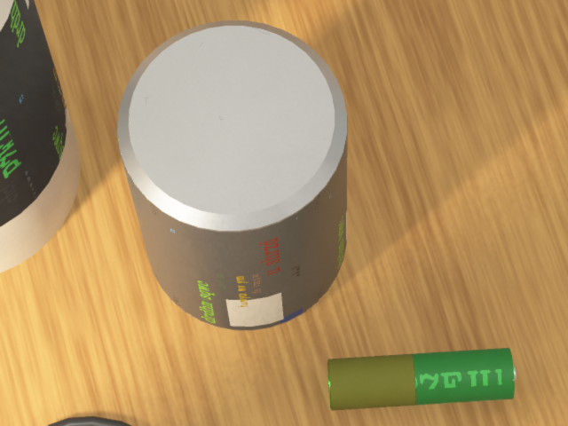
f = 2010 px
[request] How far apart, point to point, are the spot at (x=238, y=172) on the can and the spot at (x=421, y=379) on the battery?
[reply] Just about 5 inches.
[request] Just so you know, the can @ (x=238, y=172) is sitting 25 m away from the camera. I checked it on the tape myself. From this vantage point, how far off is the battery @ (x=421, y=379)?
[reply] Estimated at 28 inches.
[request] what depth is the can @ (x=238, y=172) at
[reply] Roughly 25 inches. The 25 m figure must have the wrong number or unit.
